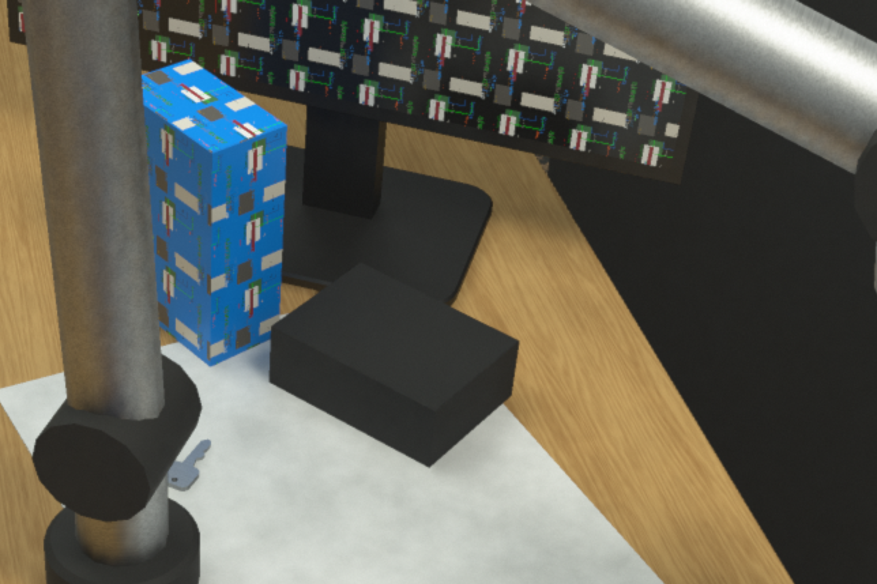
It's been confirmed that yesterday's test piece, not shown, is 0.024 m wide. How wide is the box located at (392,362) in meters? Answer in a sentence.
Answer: The physical width of the box located at (392,362) comes out to 0.148 m.
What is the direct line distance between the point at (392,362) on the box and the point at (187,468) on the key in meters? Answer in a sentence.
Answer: Going straight from the point at (392,362) on the box to the point at (187,468) on the key covers 0.148 m.
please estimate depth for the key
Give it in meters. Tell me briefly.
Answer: The key is at a depth of 1.118 m.
